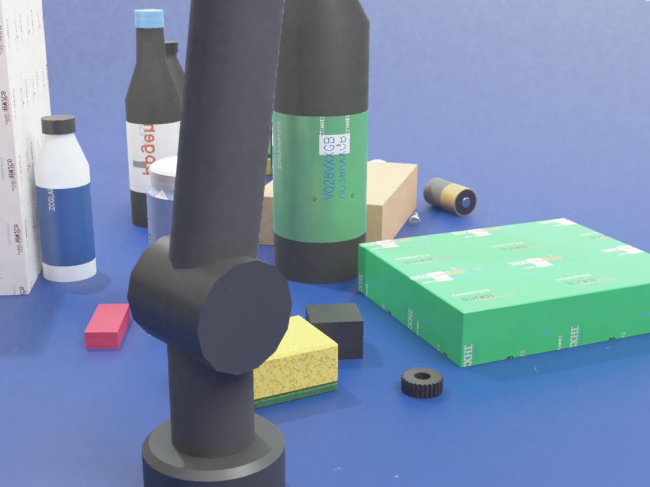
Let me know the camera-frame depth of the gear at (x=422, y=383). Looks like 66.4 centimeters.
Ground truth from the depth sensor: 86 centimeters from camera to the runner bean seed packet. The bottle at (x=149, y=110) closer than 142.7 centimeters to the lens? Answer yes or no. Yes
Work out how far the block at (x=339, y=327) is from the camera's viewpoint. Depth: 71.9 centimeters.
